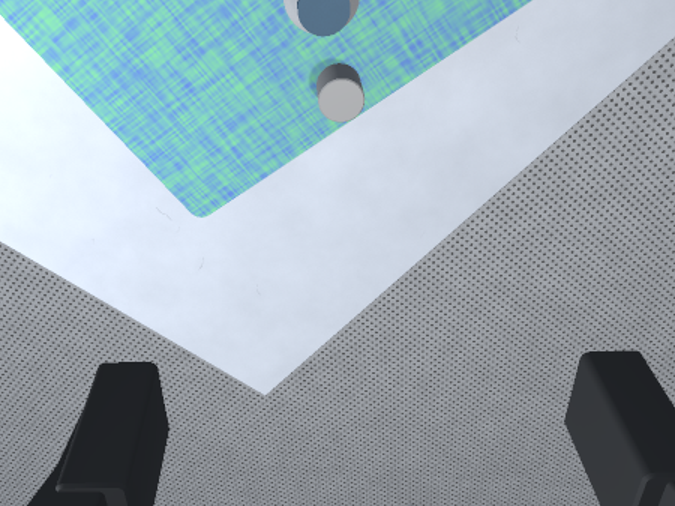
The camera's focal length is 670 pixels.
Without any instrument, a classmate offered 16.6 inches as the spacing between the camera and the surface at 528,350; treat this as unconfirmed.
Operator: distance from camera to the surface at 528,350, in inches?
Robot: 70.3
